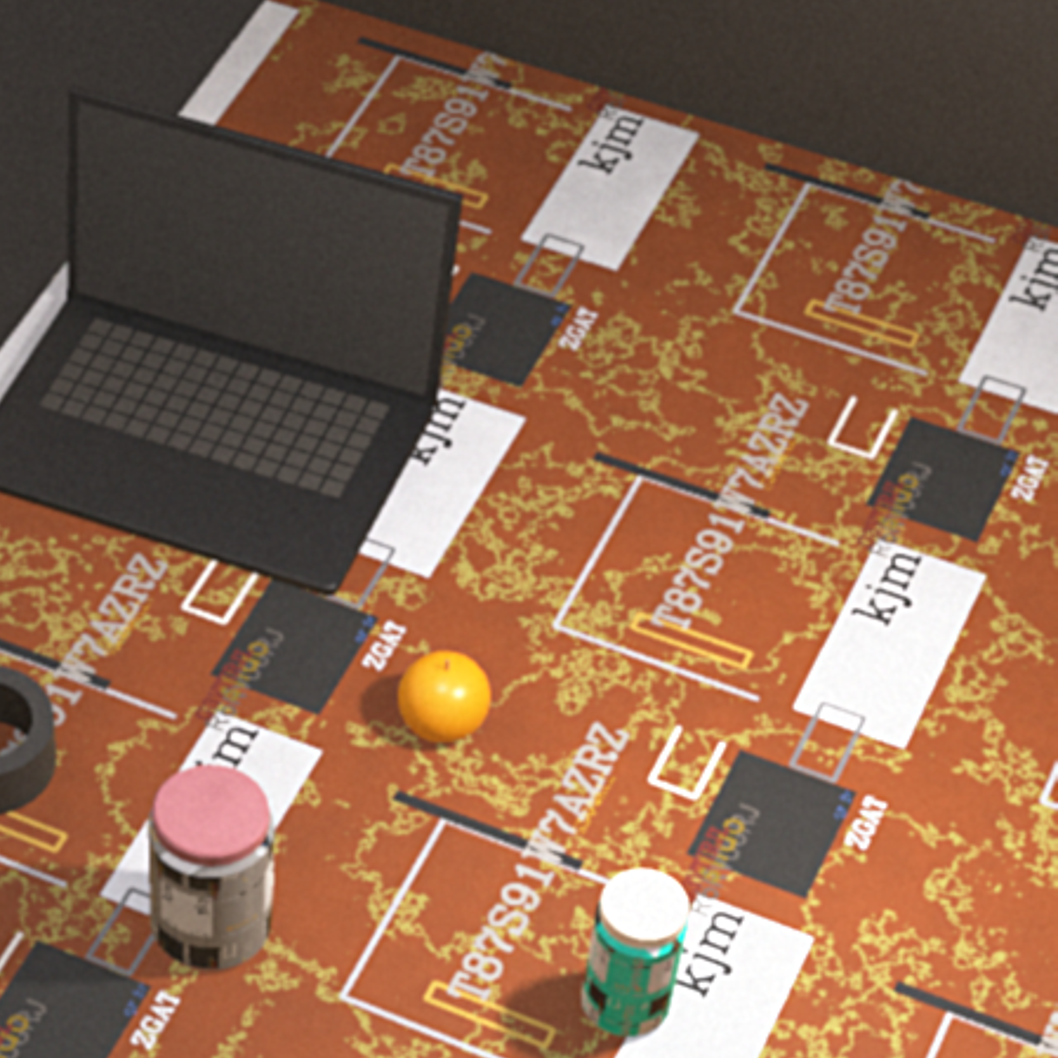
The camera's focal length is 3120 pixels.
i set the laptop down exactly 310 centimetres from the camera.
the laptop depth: 310 centimetres.
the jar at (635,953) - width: 7 centimetres.
